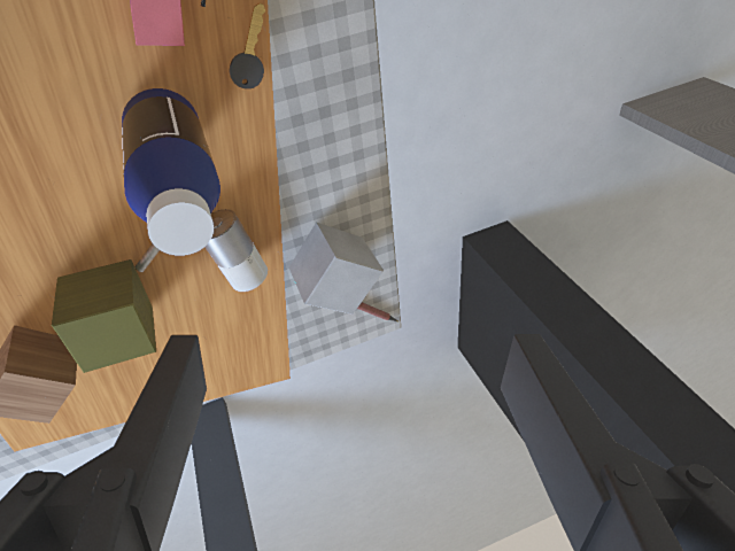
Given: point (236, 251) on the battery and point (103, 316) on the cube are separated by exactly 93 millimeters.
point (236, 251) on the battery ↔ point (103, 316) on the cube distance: 93 millimeters.
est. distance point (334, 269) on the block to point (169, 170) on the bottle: 160 millimeters.
